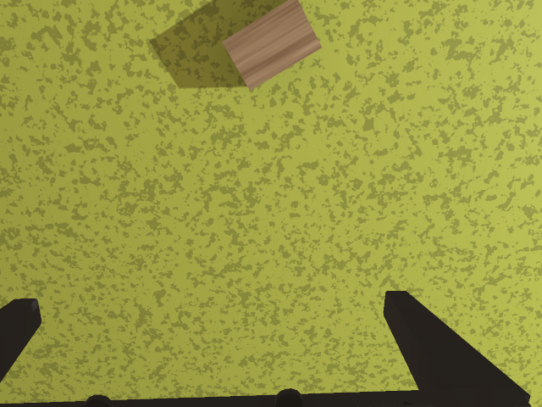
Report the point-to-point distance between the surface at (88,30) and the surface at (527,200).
approx. 0.438 metres
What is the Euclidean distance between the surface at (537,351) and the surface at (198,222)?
approx. 0.411 metres
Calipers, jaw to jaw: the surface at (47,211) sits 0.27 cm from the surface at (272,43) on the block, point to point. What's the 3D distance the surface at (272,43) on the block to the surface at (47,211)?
It looks closer to 0.27 metres, so I'd double-check that 0.27 cm.
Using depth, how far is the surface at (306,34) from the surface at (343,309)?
approx. 0.286 metres
